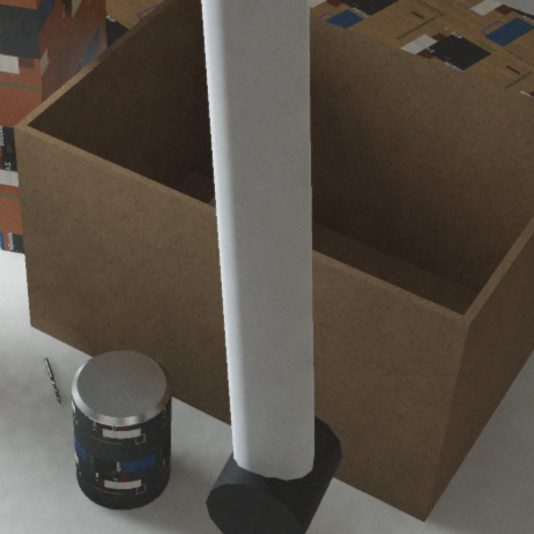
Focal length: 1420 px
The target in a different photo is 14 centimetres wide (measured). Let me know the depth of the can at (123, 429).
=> 102.6 centimetres
